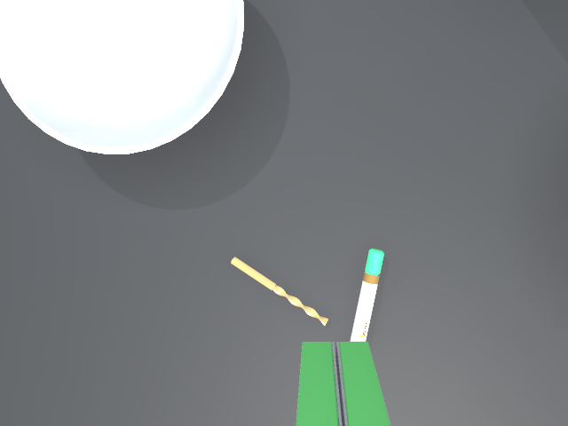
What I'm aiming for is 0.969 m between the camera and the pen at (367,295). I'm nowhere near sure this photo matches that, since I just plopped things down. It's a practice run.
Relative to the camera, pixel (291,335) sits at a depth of 0.2 m.
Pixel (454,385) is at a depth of 0.191 m.
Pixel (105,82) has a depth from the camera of 0.202 m.
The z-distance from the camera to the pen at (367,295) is 0.186 m.
